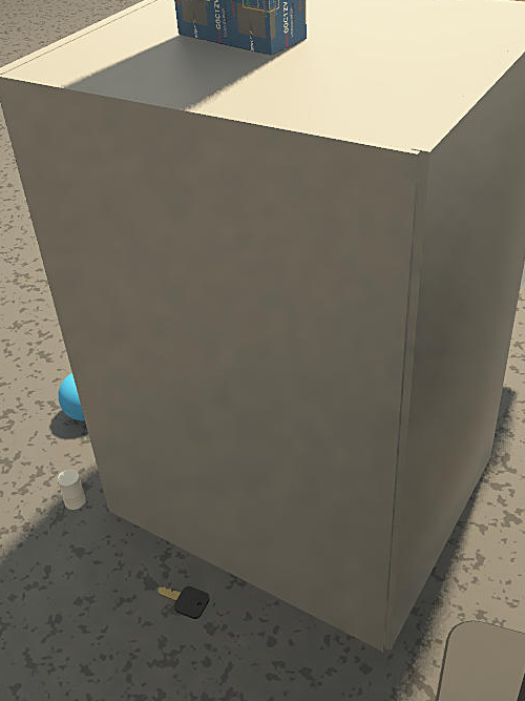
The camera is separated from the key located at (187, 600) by 711mm.
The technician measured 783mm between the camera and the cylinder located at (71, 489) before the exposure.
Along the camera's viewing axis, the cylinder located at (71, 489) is 783mm out.
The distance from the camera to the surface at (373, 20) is 549mm.
